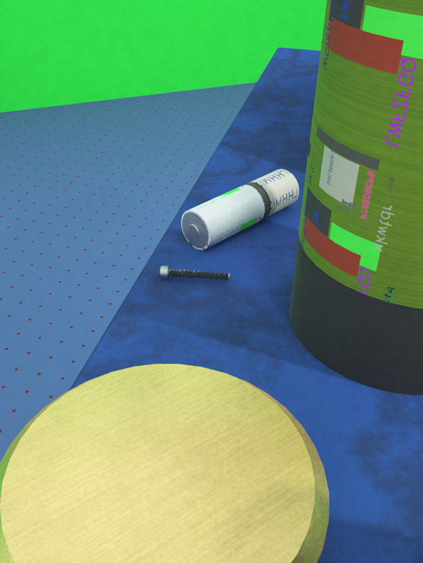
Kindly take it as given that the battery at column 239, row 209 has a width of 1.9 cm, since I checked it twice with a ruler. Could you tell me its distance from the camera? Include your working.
Physical size = 1.9 cm (from the question)
Opposite edges: (231, 190), (249, 225)
Size in the image = √((249 - 231)² + (225 - 190)²) = 39 px
Focal length ≈ 590 px
Depth = focal length × physical size / size in the image = 590 × 1.9 / 39 = 28.7 cm
